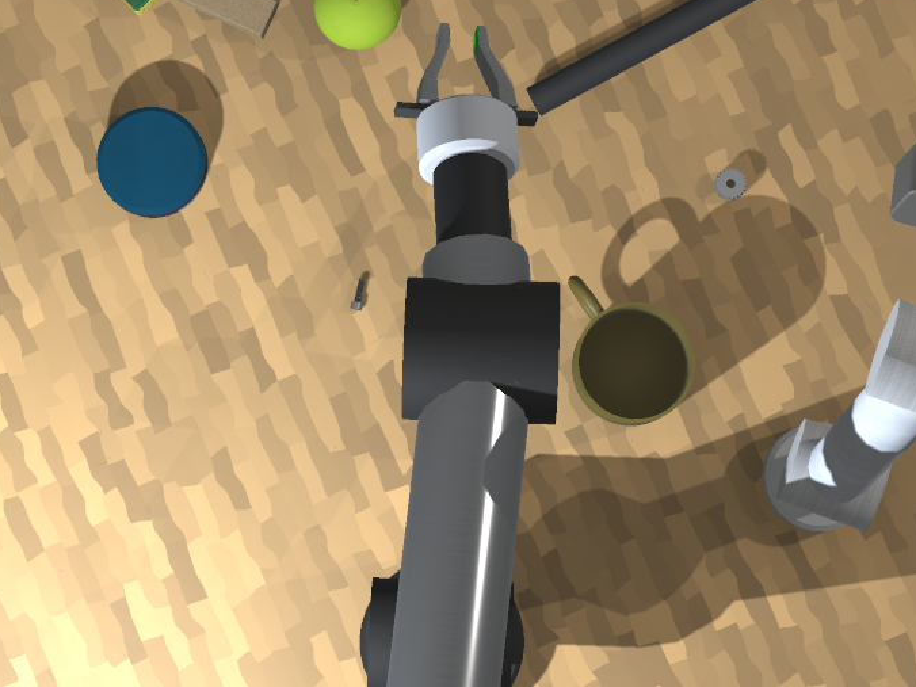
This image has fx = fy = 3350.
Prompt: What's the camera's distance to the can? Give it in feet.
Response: 8.6 ft

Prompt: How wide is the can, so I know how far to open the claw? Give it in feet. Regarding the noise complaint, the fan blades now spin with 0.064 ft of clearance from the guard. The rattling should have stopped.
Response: 0.3 ft

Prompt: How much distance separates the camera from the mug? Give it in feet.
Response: 8.6 ft

